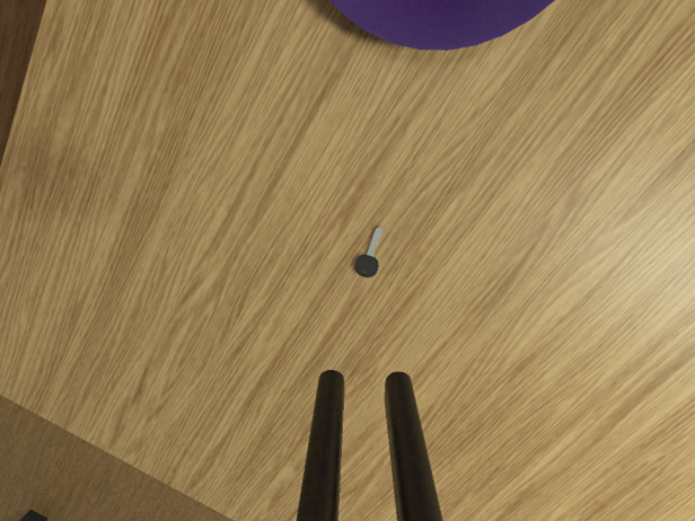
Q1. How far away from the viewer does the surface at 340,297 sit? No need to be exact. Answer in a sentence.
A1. Measured from the camera, the surface at 340,297 is 12 in away.

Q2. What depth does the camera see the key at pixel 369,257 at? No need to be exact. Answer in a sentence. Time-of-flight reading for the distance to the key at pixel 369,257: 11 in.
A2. The camera sees the key at pixel 369,257 at a depth of 11 in.

